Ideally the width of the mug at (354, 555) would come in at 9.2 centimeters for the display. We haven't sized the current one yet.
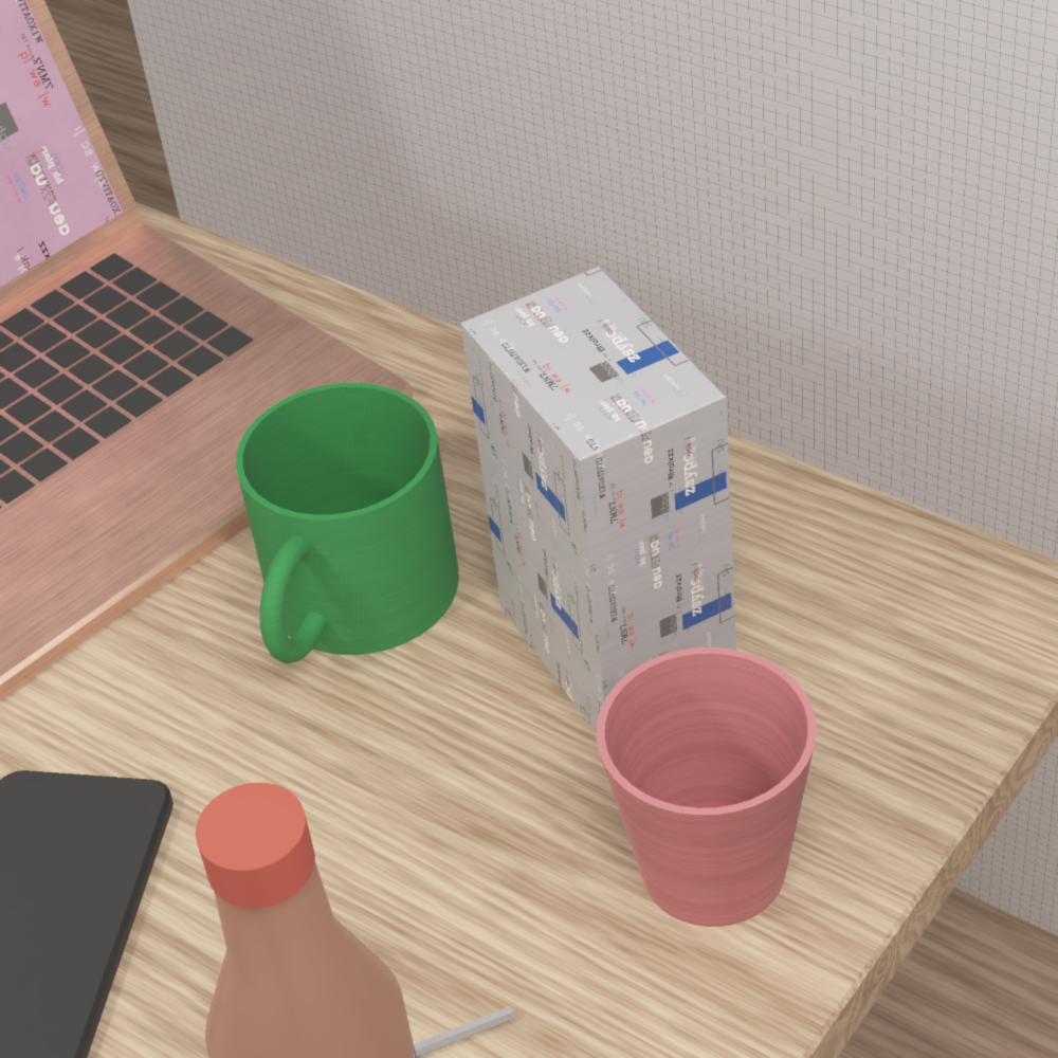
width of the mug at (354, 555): 8.2 centimeters
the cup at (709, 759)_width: 7.3 centimeters
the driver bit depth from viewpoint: 83.3 centimeters
